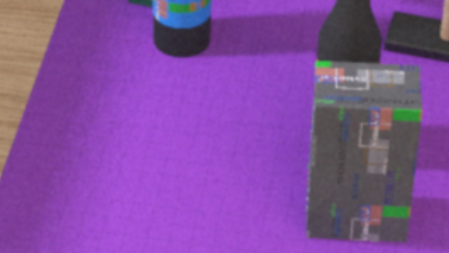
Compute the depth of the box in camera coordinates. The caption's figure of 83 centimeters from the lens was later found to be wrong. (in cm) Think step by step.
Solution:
Actual size: about 9.4 cm
Edges: (309, 148), (415, 155)
Size in the image = sqrt((415 - 309)^2 + (155 - 148)^2) = 106 px
Focal length: about 1820 px
Depth = focal length * actual size / size in the image = 1820 * 9.4 / 106 = 161.4 cm
